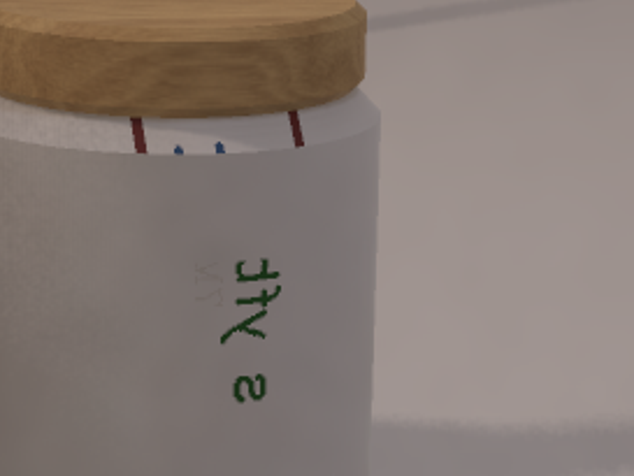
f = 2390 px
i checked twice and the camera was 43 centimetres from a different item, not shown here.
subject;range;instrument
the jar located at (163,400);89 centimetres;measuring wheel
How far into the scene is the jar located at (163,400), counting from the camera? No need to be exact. 89 centimetres
